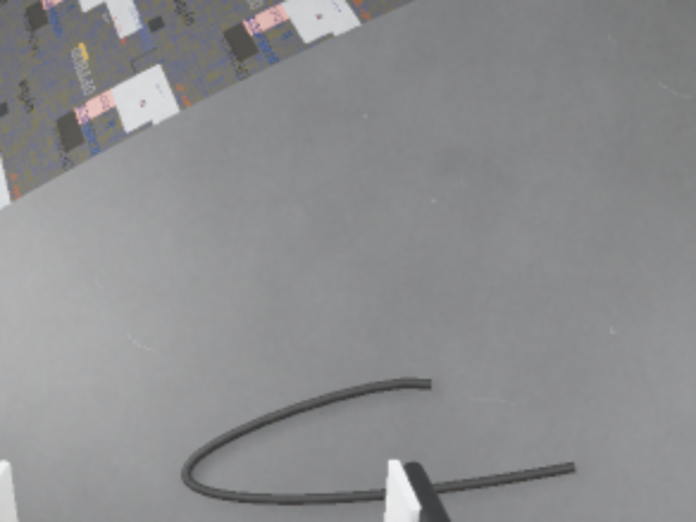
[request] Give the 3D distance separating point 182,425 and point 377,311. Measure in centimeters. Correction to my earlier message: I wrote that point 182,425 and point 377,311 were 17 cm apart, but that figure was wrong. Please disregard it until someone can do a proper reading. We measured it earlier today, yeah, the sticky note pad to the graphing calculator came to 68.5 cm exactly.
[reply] That's roughly 13.2 centimeters.
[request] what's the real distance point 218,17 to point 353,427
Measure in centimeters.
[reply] Around 123.9 centimeters.
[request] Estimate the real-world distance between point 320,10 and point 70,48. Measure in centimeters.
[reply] Around 55.2 centimeters.
